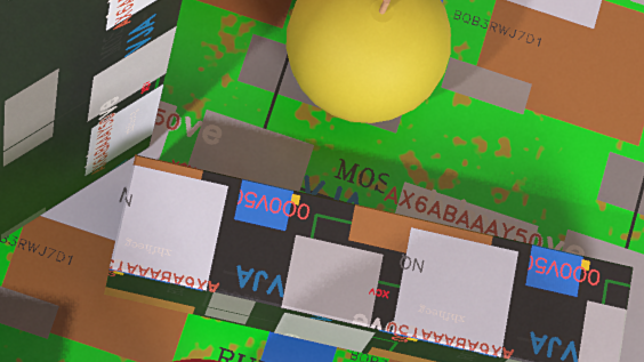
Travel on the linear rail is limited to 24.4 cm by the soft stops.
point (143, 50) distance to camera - 71.1 cm.
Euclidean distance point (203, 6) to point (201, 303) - 13.1 cm.
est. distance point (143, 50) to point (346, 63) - 11 cm.
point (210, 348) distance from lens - 80.5 cm.
